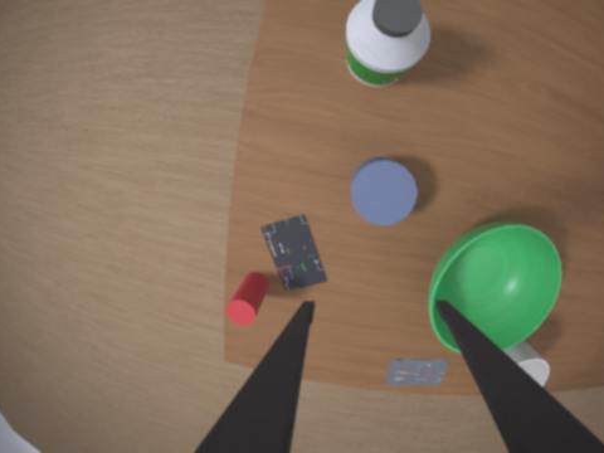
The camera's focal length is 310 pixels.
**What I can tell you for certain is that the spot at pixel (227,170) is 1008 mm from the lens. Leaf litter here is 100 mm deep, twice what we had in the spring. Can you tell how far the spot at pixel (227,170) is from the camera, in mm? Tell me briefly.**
The depth is 1008 mm.

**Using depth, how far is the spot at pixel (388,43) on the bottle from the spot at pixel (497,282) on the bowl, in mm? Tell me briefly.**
Straight line: 312 mm.

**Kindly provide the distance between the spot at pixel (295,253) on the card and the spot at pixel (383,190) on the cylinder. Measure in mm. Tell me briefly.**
Straight line: 131 mm.

